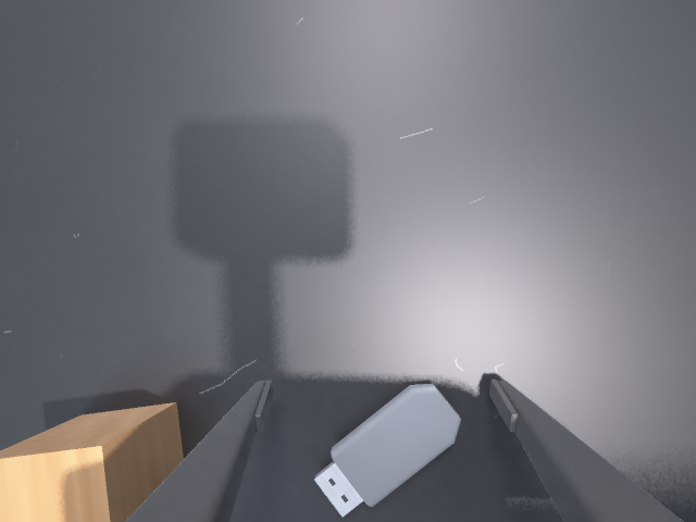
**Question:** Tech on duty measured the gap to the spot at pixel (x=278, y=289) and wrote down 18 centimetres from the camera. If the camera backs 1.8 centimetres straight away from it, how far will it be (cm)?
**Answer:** 19.8 centimetres

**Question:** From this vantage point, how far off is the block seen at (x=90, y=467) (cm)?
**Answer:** 13.4 centimetres

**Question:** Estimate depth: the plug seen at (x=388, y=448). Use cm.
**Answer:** 16.2 centimetres

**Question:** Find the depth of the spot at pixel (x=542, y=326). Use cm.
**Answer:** 16.8 centimetres

